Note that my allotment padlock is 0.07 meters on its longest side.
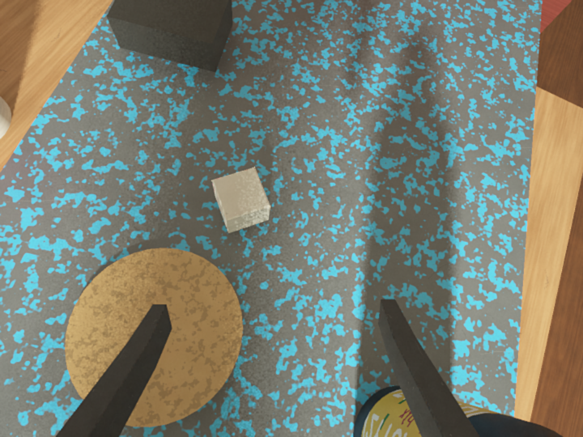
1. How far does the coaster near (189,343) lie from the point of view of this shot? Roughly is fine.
It's about 0.2 meters away.
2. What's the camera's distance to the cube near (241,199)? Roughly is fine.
It's 0.21 meters away.
